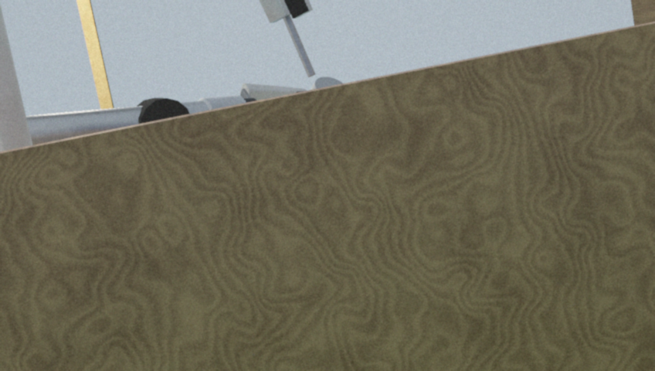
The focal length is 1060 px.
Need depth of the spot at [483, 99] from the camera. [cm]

Depth: 88 centimeters.

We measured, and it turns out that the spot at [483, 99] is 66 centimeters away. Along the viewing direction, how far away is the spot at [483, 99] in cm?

That's 66 centimeters.

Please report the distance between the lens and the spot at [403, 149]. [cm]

Depth: 66 centimeters.

